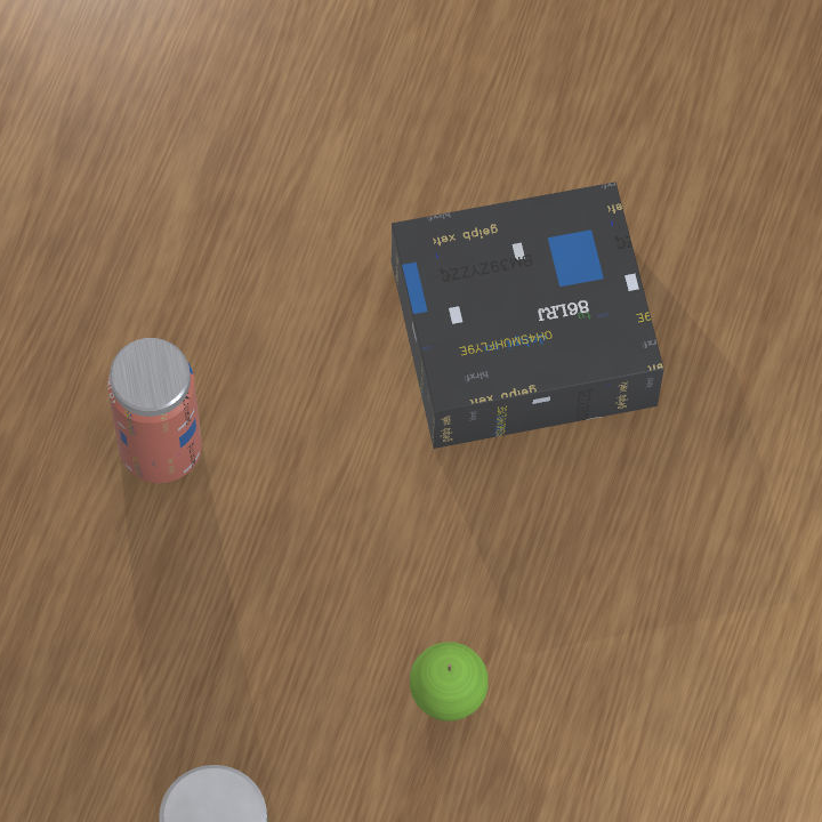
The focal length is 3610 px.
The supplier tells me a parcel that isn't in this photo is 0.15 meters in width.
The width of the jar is 0.07 meters.
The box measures 0.2 meters across.
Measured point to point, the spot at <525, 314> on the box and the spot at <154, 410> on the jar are 0.33 meters apart.
